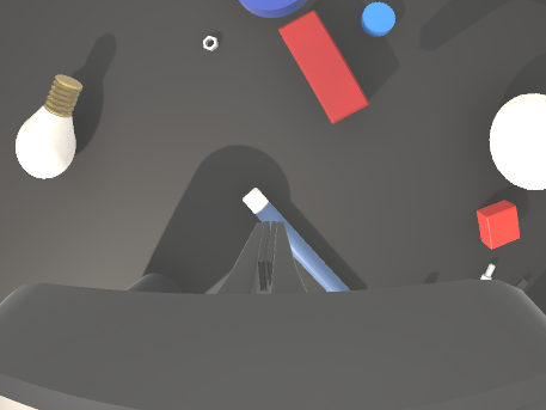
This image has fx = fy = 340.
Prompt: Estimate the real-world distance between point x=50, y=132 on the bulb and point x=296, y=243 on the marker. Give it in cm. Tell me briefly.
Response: 20.7 centimetres

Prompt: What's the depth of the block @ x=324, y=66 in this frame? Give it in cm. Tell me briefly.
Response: 19.3 centimetres or so.

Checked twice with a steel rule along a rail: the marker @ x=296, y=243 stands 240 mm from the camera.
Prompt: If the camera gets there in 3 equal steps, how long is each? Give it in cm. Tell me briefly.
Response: That would be 8 centimetres.

